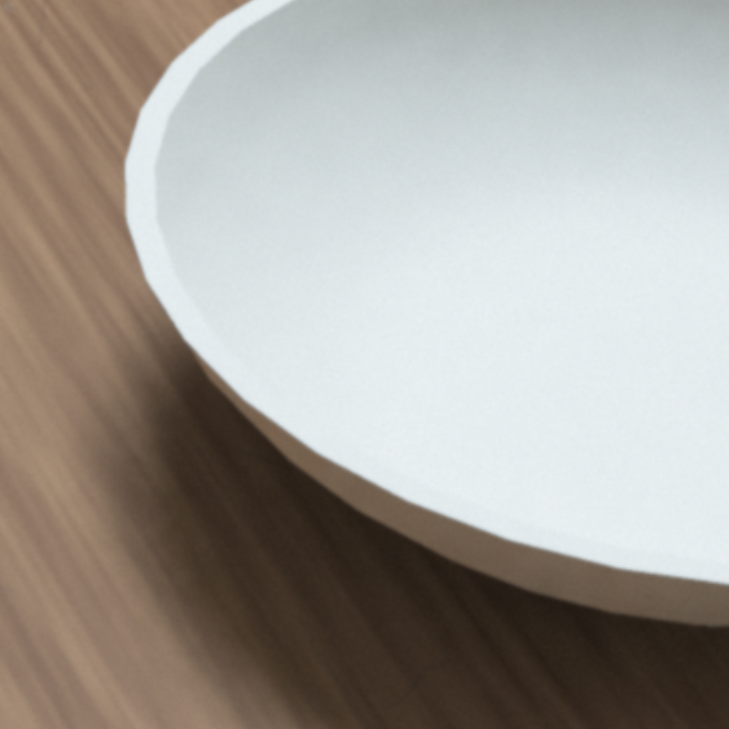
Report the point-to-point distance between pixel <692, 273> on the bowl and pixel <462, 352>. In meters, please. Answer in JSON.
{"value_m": 0.033}
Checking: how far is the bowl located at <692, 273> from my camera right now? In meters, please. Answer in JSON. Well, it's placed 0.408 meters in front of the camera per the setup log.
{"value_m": 0.408}
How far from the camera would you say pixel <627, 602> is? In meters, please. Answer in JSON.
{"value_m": 0.337}
